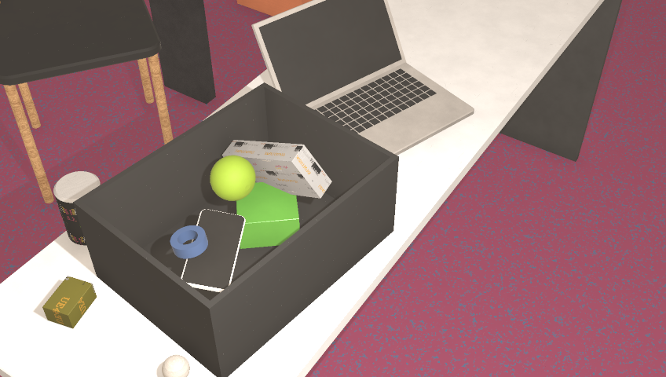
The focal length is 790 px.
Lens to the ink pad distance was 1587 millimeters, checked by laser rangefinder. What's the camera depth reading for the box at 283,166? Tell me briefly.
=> I'd estimate 1269 millimeters.
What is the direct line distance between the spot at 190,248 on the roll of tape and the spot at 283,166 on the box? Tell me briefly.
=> It's about 199 millimeters.
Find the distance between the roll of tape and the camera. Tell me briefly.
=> 1194 millimeters or so.
